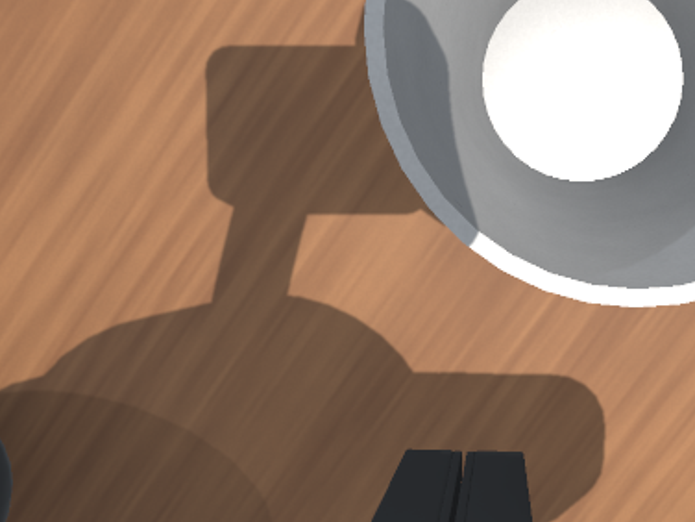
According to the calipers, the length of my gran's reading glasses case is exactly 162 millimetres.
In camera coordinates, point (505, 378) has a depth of 238 millimetres.
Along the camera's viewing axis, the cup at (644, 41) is 214 millimetres out.
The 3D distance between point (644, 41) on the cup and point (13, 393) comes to 208 millimetres.
